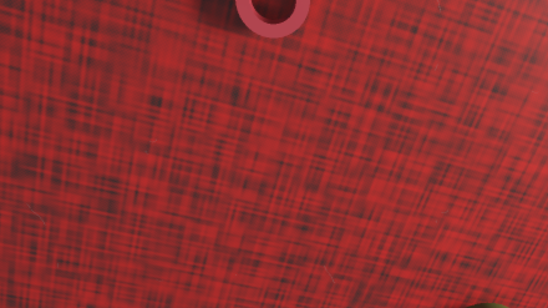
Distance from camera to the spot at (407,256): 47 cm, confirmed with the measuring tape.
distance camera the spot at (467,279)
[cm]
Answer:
Relative to the camera, the spot at (467,279) sits at a depth of 48.2 cm.
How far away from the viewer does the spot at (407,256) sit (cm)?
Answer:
The range from the camera to the spot at (407,256) is 47 cm.
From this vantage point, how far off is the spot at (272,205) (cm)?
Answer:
The spot at (272,205) sits 44.8 cm from the camera.
